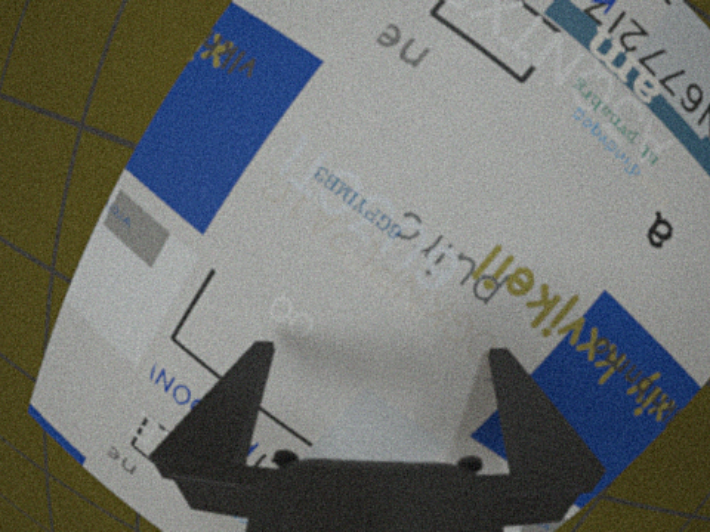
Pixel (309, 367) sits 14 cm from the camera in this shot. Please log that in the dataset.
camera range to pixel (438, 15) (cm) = 11
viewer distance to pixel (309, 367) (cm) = 14
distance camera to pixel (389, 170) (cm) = 12
